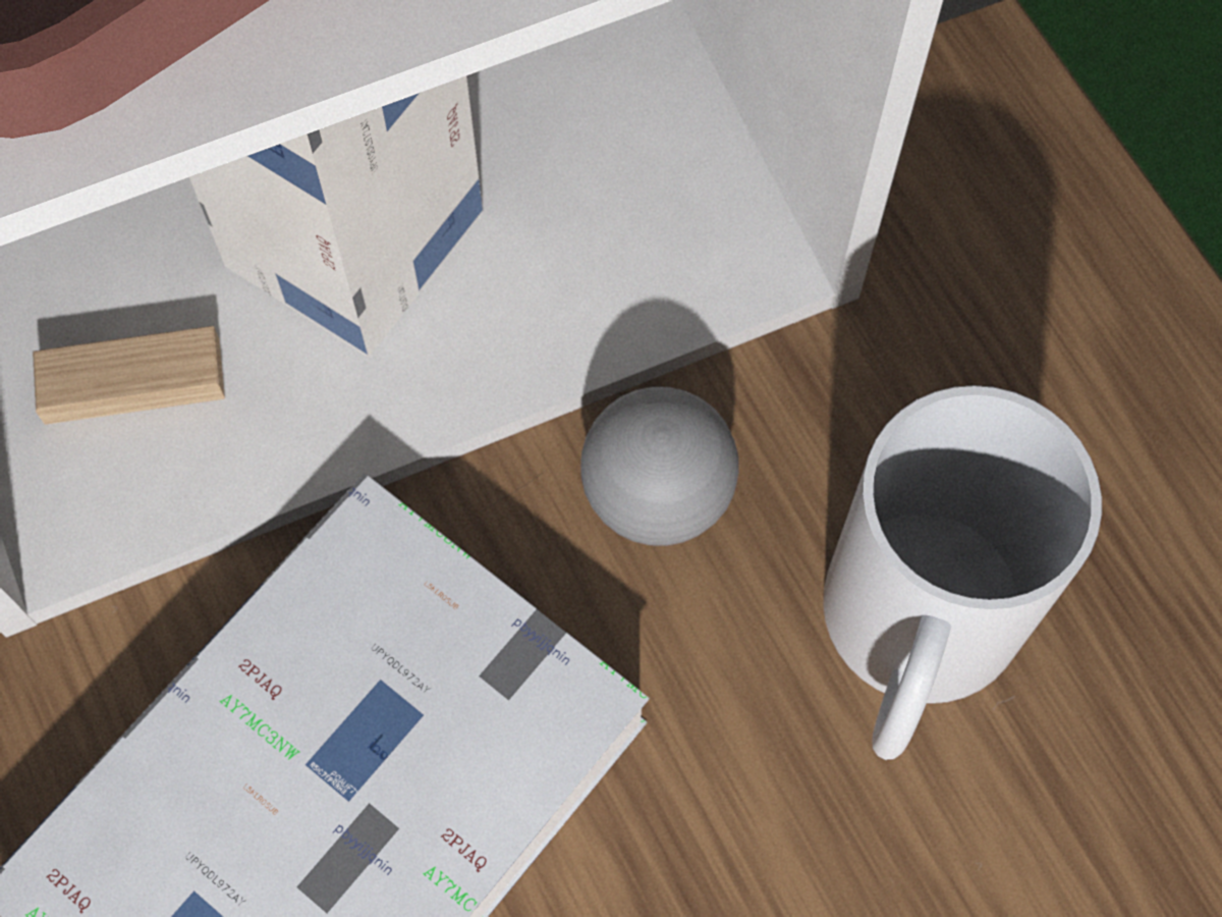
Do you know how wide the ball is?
5.5 cm.

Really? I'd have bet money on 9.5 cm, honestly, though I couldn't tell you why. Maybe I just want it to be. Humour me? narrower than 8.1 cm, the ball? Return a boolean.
True

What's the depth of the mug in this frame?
69.7 cm.

